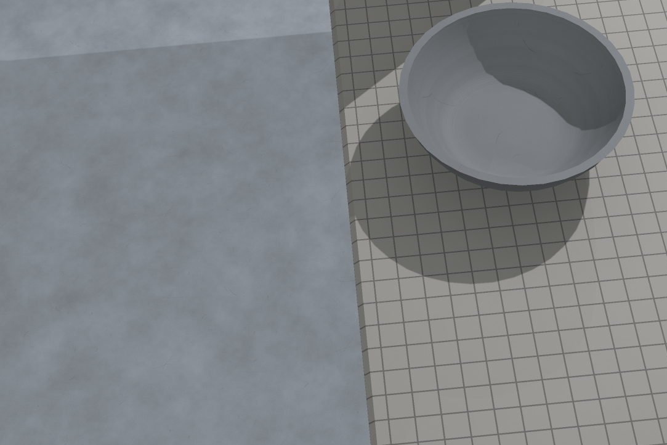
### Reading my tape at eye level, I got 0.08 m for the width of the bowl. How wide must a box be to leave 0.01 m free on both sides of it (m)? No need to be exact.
Going by the figure you gave, it's 0.1 m.

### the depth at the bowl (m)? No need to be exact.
The depth is 0.41 m.

